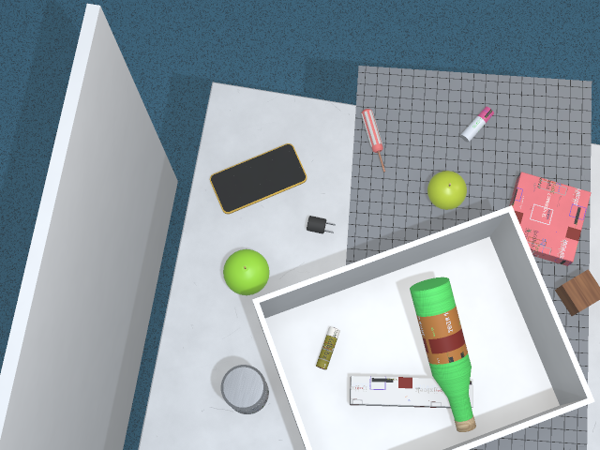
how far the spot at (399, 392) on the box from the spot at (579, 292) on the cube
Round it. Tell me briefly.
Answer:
Roughly 32cm in a straight line.
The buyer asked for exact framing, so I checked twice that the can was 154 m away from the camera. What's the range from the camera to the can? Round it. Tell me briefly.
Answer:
I think there's been a mix-up: it looks like 154cm, not 154 m.
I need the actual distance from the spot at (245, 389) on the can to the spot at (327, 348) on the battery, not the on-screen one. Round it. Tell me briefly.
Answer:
They're about 17cm apart.
